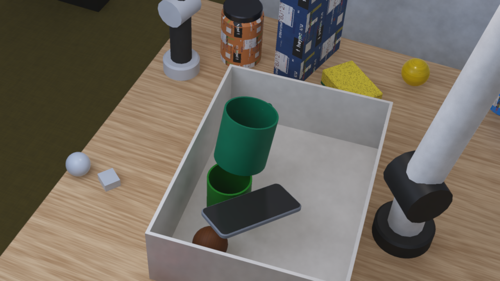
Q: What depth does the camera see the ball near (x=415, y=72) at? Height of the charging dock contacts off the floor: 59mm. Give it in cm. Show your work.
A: Actual size: about 5.5 cm
Opposite edges: (405, 82), (425, 62)
Size in the image = sqrt((425 - 405)^2 + (82 - 62)^2) = 28 px
Focal length: about 720 px
Depth = focal length * actual size / size in the image = 720 * 5.5 / 28 = 141.4 cm
